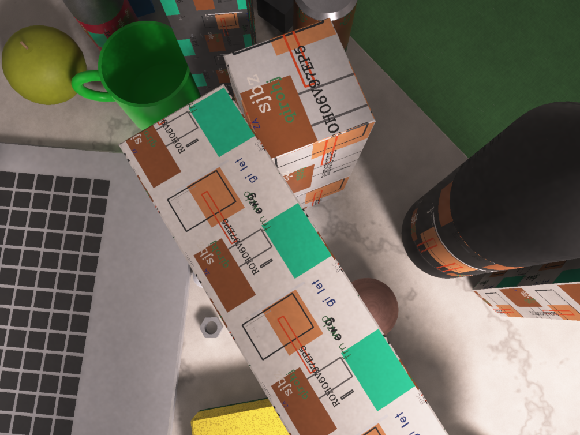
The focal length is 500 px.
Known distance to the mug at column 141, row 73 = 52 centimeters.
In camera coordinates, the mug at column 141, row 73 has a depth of 52 centimeters.
